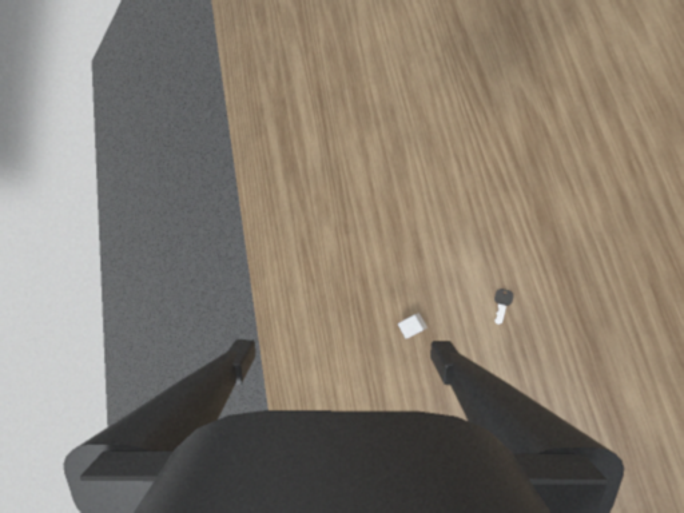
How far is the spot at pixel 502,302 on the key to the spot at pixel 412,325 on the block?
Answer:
Around 116 millimetres
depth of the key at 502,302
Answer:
Around 327 millimetres
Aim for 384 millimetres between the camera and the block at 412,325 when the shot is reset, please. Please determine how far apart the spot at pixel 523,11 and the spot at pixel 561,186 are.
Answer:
Around 225 millimetres
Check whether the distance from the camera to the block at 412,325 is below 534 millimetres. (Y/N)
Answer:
Y
